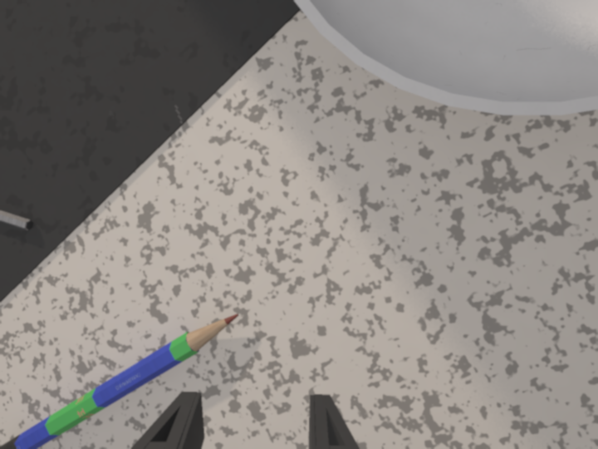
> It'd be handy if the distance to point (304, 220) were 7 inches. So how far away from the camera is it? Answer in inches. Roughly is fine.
5 inches
